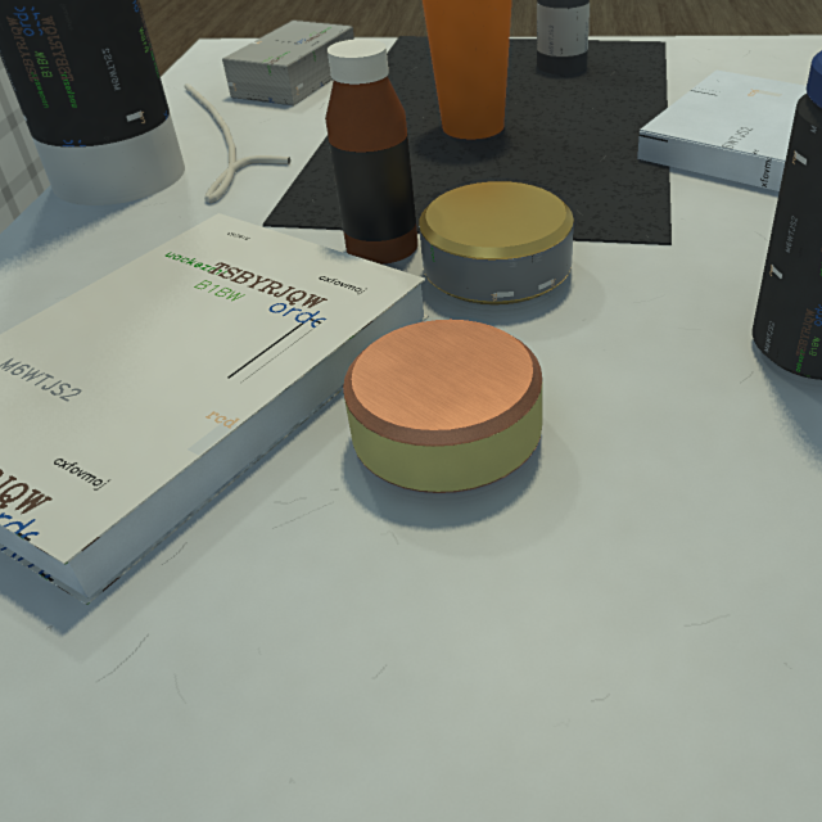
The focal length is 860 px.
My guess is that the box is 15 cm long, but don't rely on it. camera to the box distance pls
roughly 68 cm
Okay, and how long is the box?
roughly 12.3 cm
